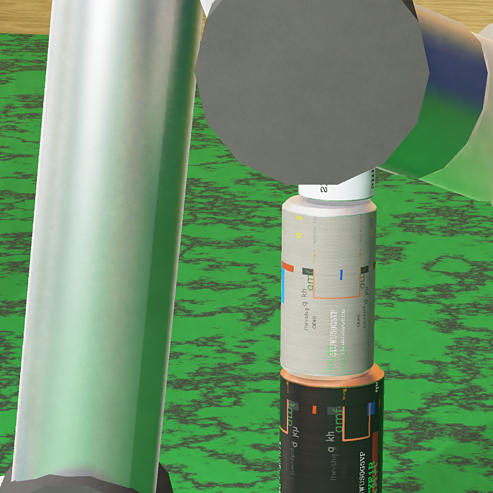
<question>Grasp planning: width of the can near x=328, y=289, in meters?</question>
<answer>~0.07 metres</answer>
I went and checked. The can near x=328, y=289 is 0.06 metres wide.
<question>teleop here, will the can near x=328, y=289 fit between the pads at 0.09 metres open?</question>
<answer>yes</answer>
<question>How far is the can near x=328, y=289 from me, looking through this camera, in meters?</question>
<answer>~1.6 metres</answer>
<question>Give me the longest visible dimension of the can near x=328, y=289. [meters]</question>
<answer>~0.11 metres</answer>
